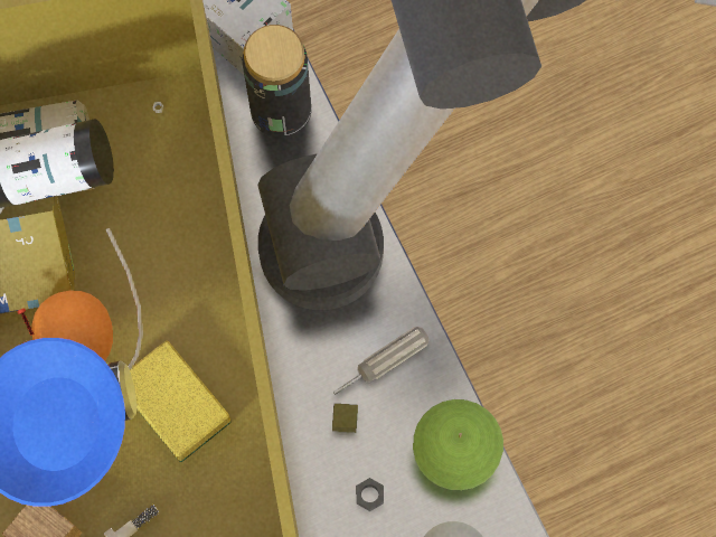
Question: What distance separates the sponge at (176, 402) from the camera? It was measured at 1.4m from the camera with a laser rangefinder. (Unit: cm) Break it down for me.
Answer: Distance ≈ 140.0 cm (given)
There's nothing to calculate: the depth is 140.0 cm.
